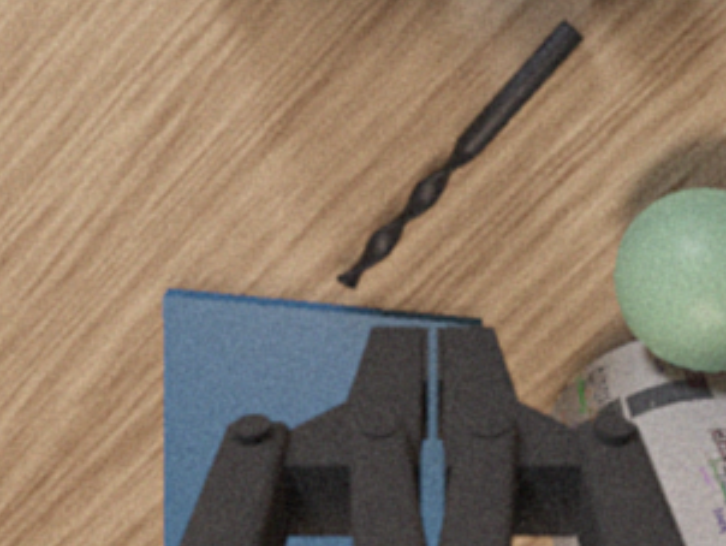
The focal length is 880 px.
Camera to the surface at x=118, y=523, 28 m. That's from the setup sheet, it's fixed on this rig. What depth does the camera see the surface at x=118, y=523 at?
It looks closer to 28.2 cm, so I'd double-check that 28 m.
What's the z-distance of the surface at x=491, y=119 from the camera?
20.9 cm.
